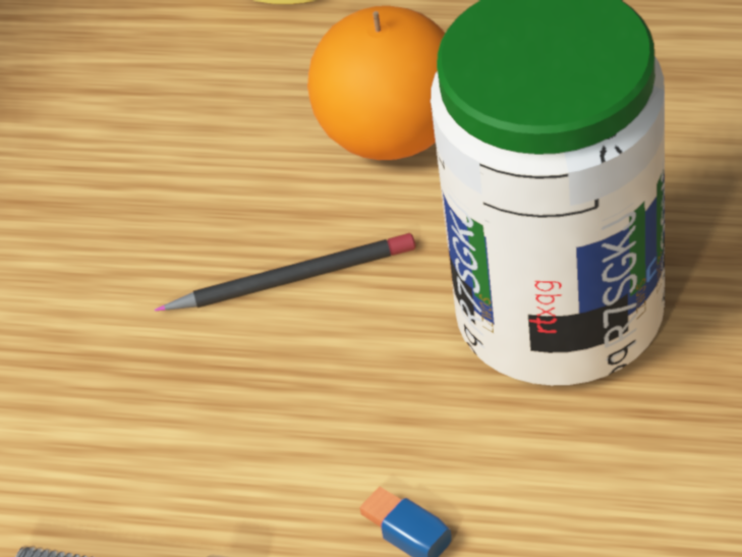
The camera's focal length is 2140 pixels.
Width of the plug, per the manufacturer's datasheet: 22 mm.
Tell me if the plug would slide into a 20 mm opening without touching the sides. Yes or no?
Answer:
No
